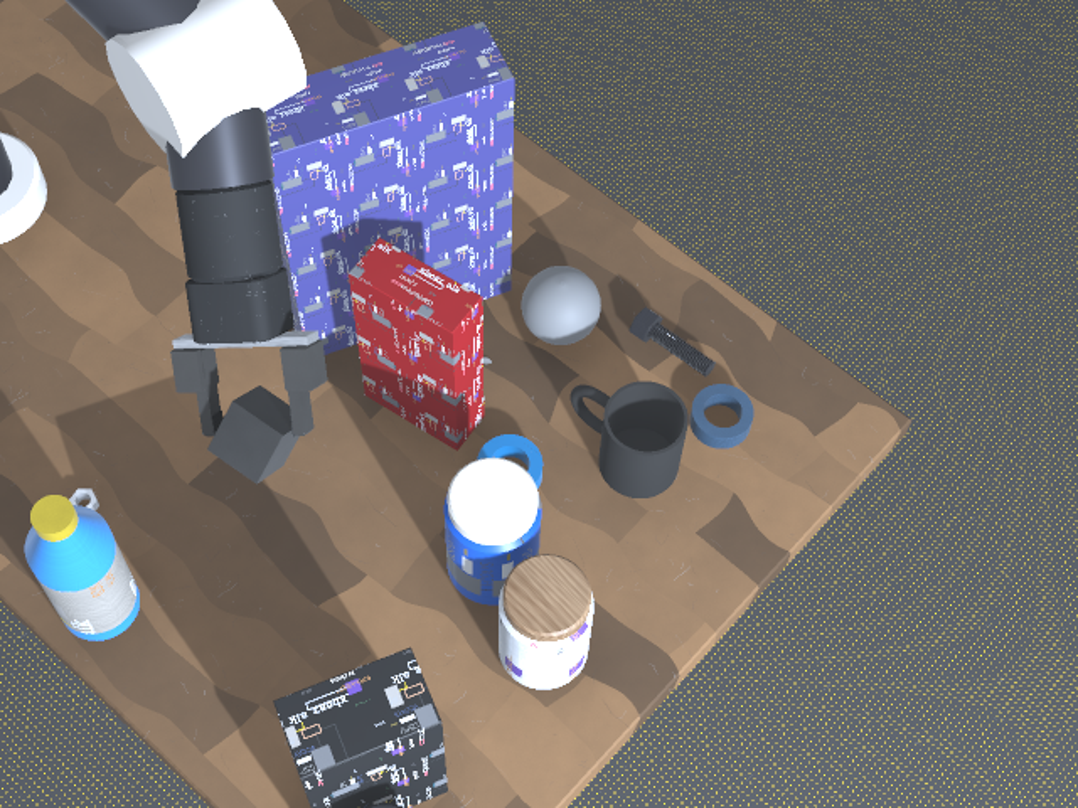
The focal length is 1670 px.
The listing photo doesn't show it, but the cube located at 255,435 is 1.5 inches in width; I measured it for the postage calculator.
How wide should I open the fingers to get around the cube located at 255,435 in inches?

1.5

